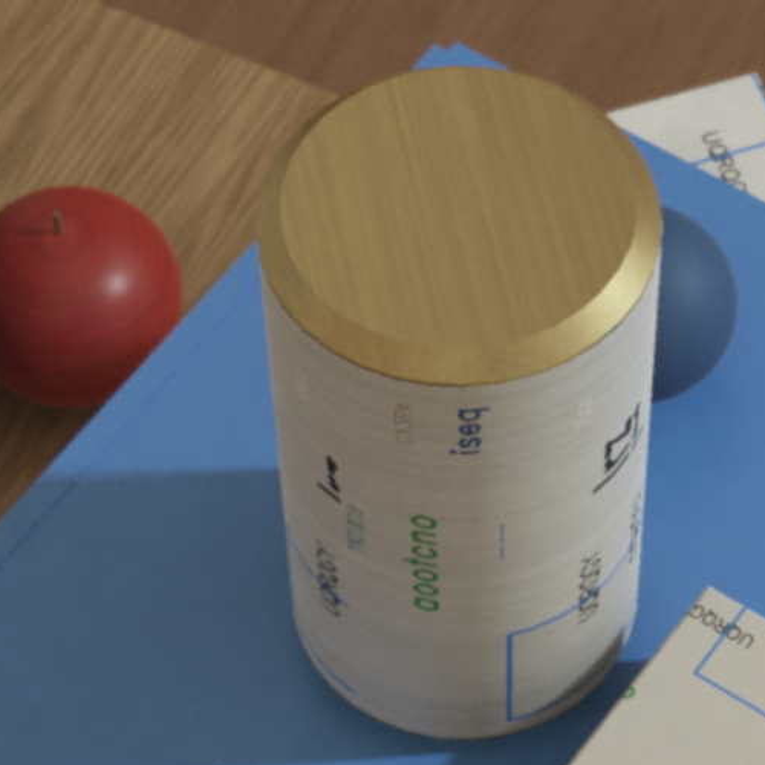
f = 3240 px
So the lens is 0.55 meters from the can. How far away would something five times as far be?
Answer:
2.75 meters
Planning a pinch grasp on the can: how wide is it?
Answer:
Around 0.069 meters
